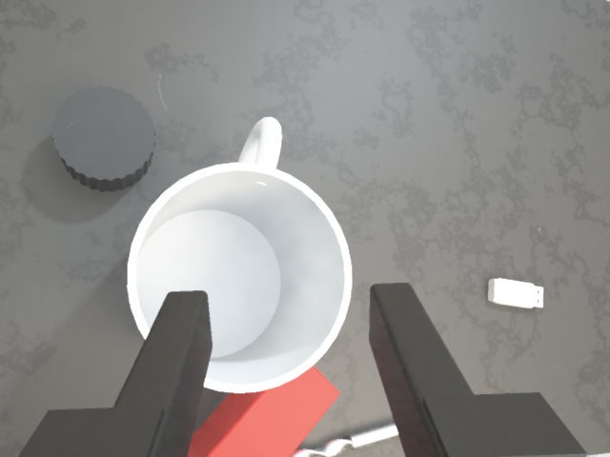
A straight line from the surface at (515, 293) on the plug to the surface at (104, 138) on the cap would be 27.9 cm long.
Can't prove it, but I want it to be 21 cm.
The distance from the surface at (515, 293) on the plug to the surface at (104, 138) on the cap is 27.9 cm.
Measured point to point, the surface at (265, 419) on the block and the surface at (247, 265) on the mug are 8.8 cm apart.
